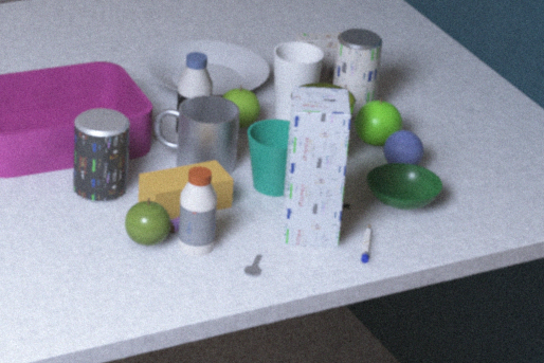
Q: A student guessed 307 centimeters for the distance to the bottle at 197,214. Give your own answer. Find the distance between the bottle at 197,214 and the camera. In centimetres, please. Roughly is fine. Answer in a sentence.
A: That's 265 centimeters.
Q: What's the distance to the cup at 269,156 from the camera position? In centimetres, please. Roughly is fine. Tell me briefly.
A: Approximately 279 centimeters.
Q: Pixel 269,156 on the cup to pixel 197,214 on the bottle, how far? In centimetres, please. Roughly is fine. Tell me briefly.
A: ~18 centimeters
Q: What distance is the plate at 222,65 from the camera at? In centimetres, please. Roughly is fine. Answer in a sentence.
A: It's 316 centimeters away.
